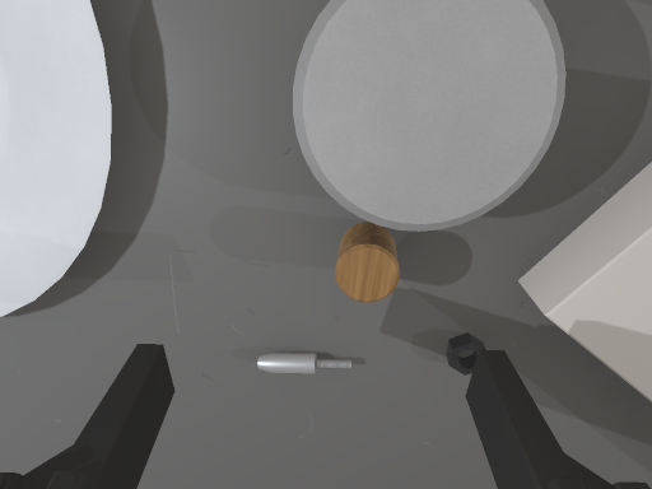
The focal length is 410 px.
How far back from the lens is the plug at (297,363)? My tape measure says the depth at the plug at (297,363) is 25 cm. 25 cm from the camera.
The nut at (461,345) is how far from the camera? 23.5 cm from the camera.
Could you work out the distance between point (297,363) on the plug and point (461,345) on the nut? 9.8 cm
